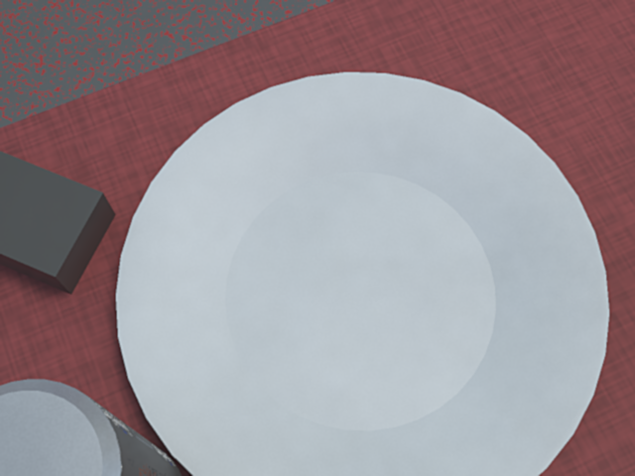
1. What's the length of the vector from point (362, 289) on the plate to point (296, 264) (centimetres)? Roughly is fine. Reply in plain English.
Close to 3 centimeters.
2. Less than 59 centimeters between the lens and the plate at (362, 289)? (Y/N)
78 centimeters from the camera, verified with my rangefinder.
N.
